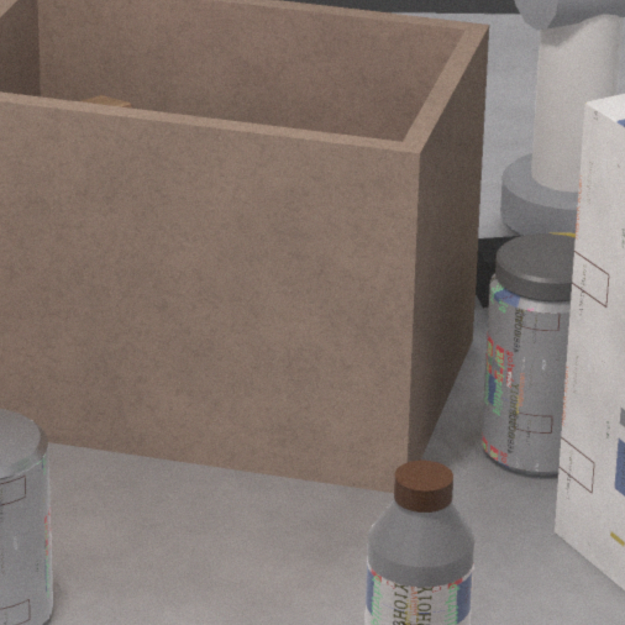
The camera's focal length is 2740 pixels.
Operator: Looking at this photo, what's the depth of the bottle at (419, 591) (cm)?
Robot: 139
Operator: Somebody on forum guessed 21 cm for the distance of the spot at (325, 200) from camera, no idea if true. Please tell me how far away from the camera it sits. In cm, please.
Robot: 153
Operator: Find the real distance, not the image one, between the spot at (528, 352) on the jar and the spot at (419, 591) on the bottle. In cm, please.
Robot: 24
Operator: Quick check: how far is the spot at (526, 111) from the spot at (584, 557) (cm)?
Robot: 63
